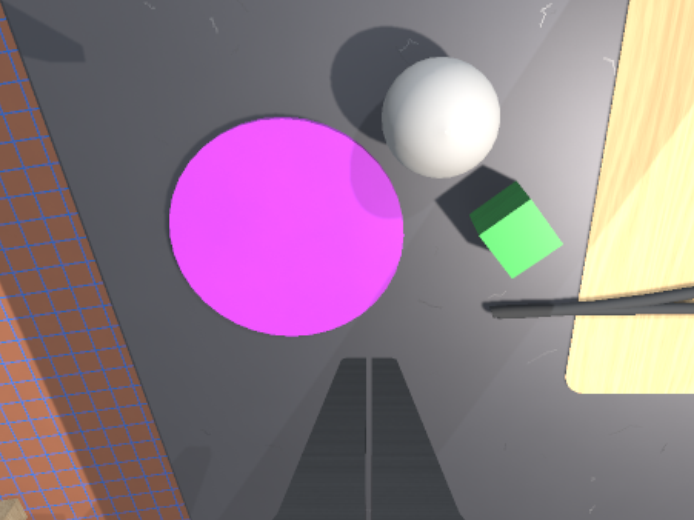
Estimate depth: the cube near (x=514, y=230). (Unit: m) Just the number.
0.242
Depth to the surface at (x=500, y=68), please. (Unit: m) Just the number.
0.241
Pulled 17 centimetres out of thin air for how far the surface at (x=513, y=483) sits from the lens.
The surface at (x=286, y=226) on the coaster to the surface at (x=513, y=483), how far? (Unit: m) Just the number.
0.183
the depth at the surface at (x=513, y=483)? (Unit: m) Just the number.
0.326
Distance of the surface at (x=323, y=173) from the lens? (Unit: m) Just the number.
0.255
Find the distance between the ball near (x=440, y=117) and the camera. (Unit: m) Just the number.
0.207
